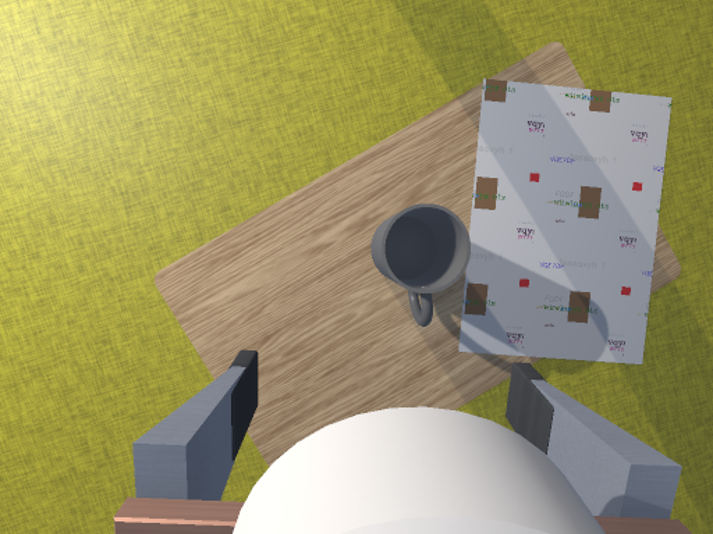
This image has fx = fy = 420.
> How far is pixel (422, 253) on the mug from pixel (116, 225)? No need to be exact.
13 inches
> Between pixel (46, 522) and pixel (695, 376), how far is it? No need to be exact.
29 inches
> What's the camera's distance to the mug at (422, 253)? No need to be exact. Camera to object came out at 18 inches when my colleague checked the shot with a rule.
18 inches
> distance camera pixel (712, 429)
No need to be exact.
19 inches
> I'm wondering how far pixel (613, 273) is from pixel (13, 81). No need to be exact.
26 inches
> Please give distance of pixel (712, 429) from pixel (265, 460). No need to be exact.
20 inches
